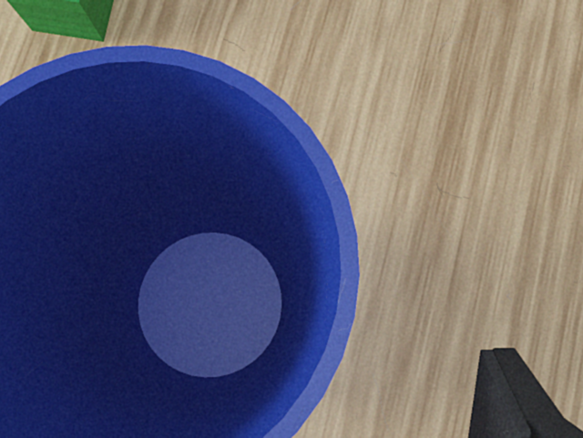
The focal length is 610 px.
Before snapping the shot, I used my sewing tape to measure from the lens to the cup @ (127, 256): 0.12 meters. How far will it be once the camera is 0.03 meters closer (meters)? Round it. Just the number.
0.09
